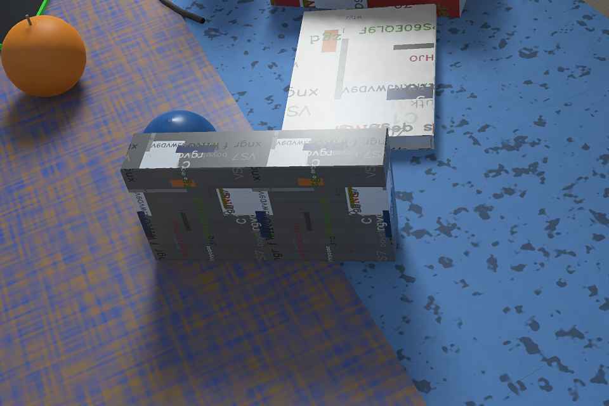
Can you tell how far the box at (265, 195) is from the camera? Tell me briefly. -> 64.1 cm, roughly.
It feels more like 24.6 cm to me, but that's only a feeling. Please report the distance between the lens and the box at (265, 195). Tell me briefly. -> 64.1 cm.
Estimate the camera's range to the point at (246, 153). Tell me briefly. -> 63.4 cm from the camera.
